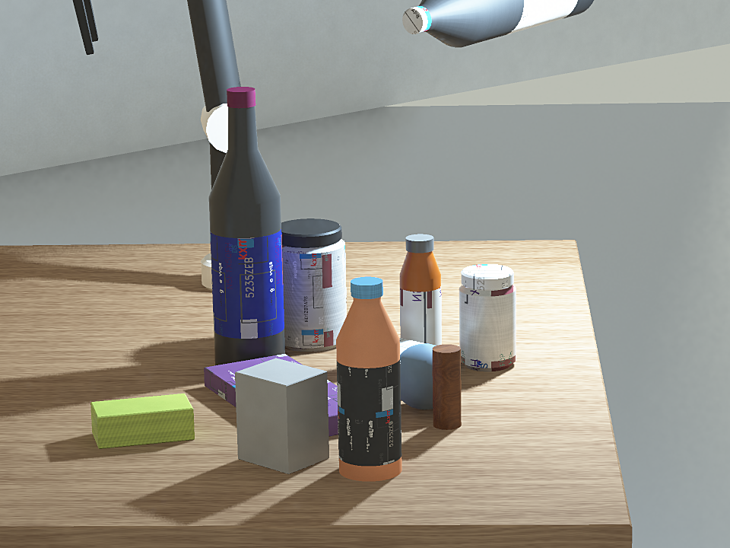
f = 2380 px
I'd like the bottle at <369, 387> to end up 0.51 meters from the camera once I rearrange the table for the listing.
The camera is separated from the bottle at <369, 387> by 2.19 meters.
